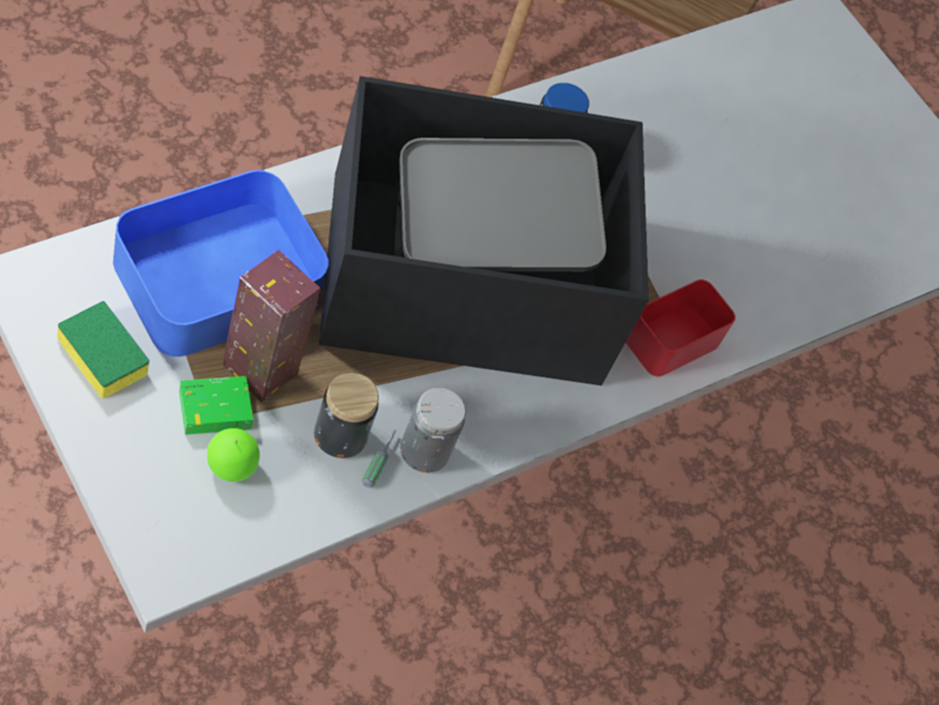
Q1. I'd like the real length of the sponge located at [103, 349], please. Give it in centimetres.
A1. 12 cm

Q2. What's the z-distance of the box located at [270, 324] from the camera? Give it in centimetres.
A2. 221 cm

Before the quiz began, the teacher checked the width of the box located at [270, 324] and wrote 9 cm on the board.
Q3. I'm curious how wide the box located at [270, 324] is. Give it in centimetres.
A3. 9 cm

